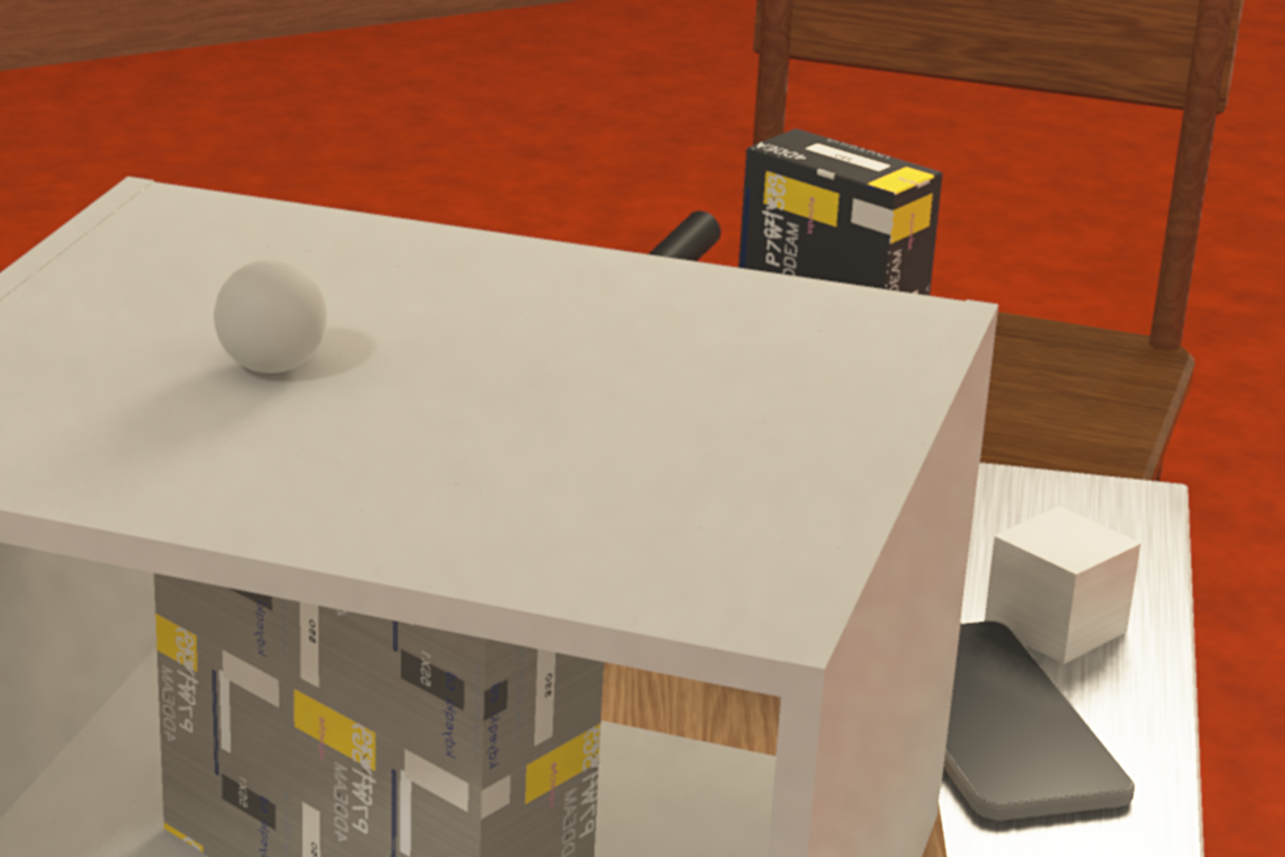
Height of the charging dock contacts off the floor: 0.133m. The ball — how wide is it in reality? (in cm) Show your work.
Depth ≈ 94.5 cm
Opposite edges: (230, 276), (310, 355)
Size in the image = √((310 - 230)² + (355 - 276)²) = 112 px
Focal length ≈ 2730 px
Actual size = depth · size in the image / focal length = 94.5 · 112 / 2730 = 3.9 cm
